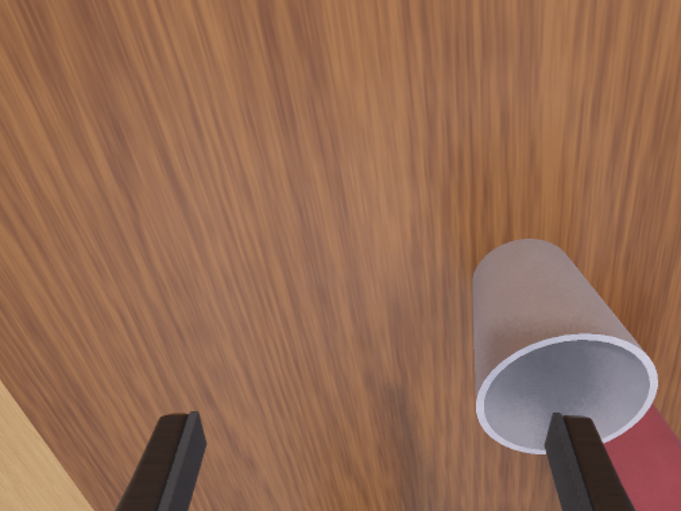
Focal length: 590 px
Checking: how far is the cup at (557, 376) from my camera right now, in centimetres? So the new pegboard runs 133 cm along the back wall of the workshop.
Around 26.8 cm.
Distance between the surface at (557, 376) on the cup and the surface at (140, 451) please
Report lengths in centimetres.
About 25.4 cm apart.
